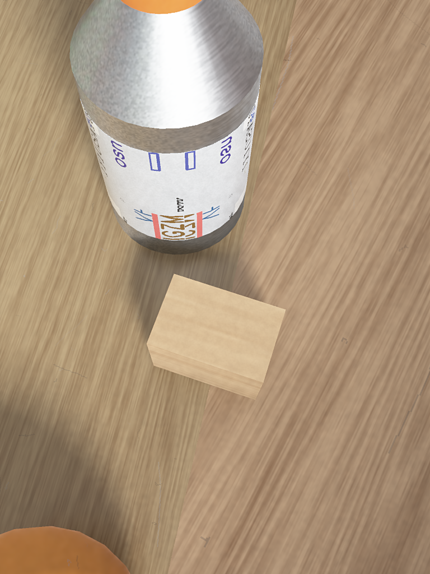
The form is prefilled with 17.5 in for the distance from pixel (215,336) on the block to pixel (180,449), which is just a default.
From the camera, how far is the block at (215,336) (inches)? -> 8.6 in
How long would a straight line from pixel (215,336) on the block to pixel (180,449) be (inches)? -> 2.1 in
